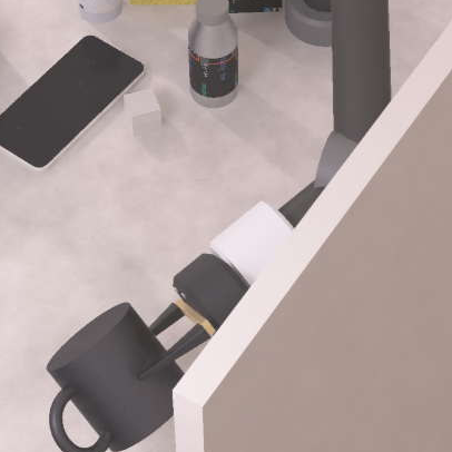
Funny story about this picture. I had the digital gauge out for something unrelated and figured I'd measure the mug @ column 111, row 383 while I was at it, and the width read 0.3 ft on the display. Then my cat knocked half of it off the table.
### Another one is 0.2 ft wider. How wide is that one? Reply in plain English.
It works out to 0.5 ft.

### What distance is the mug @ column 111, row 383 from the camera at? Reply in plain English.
The depth is 3.9 ft.

